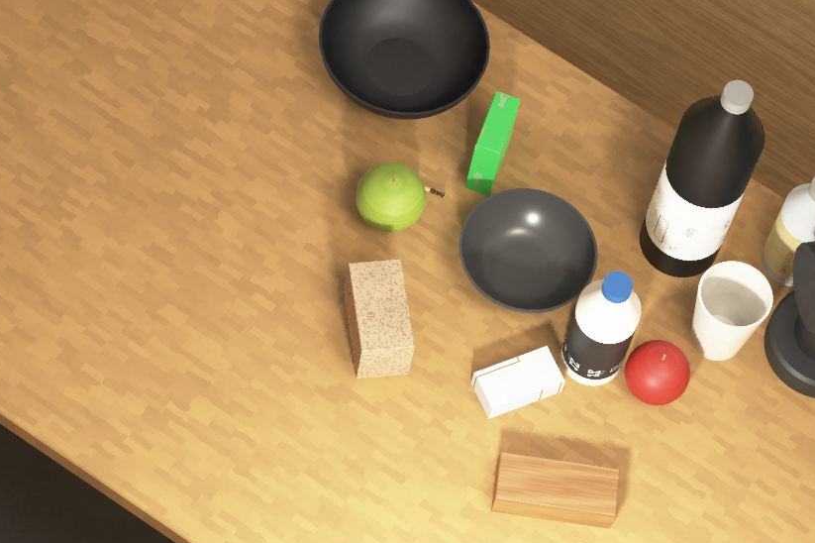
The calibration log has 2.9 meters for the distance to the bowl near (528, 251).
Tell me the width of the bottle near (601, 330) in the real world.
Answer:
~0.06 meters.
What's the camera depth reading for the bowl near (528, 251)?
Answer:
2.9 meters.
